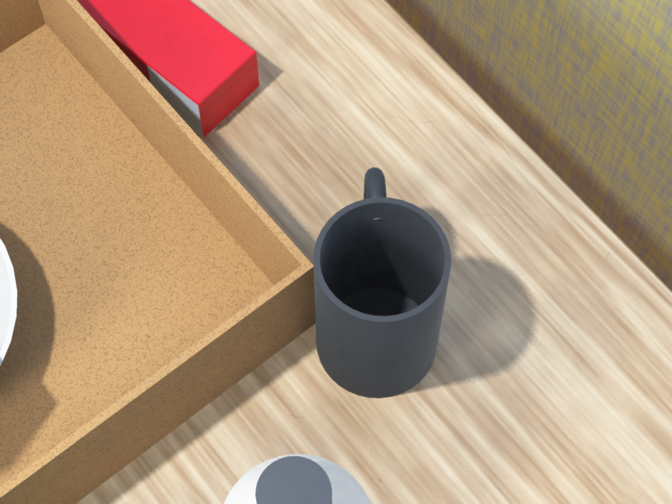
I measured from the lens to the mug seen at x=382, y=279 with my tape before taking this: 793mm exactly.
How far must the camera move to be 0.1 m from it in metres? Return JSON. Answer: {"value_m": 0.693}
